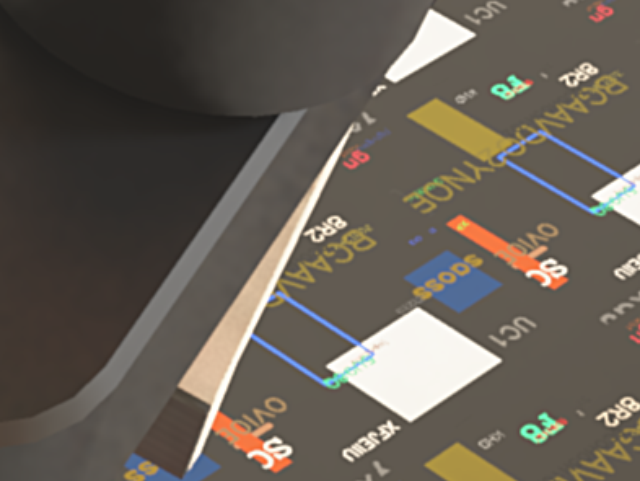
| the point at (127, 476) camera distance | 2.11 metres |
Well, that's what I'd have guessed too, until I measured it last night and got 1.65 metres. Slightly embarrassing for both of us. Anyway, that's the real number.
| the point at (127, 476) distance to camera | 1.65 metres |
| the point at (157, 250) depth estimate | 0.26 metres |
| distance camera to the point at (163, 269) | 0.26 metres |
